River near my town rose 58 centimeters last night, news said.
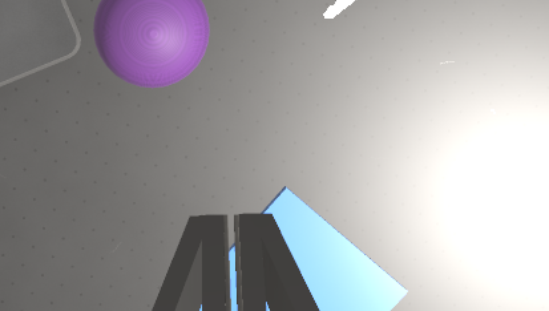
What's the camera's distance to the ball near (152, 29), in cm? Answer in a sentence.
The ball near (152, 29) sits about 40.4 centimeters away.
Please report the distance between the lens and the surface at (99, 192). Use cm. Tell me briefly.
Maybe 47.3 centimeters.
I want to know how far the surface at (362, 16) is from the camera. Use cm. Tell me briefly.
Roughly 47.7 centimeters.
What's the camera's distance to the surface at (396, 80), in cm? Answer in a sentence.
The camera is 48.7 centimeters from the surface at (396, 80).
